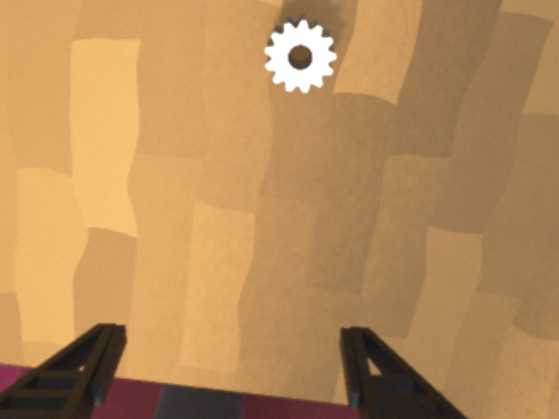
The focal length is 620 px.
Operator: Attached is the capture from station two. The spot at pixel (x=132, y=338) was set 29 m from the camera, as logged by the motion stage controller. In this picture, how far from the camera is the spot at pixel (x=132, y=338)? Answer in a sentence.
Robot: I think there's been a mix-up: it looks like 28.6 cm, not 29 m.
